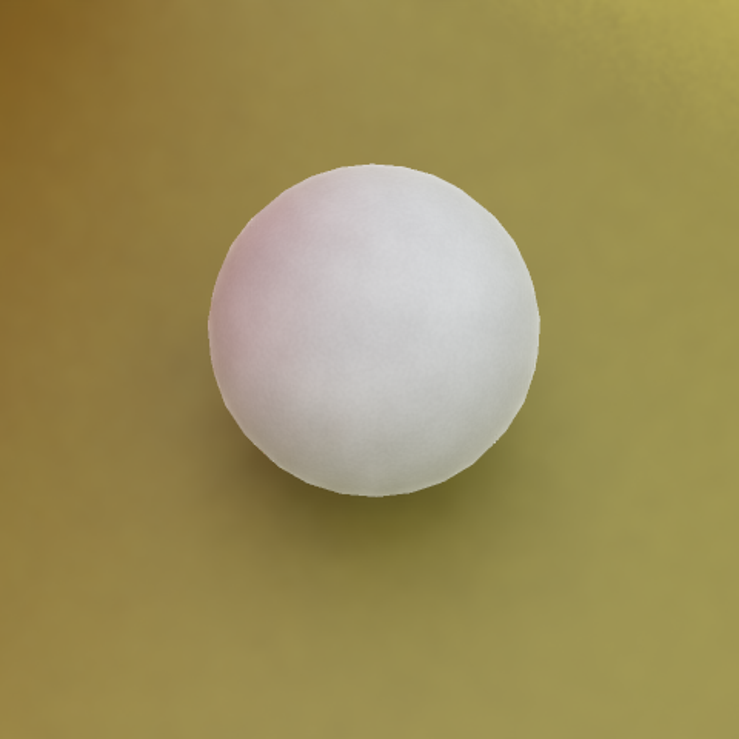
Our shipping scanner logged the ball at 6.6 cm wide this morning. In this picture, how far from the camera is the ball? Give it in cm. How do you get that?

True size = 6.6 cm (given)
Endpoints: (257, 446), (490, 213)
Size in pixels = √((490 - 257)² + (446 - 213)²) = 330 px
Focal length ≈ 1670 px
Distance = focal length · true size / size in pixels = 1670 · 6.6 / 330 = 33.4 cm
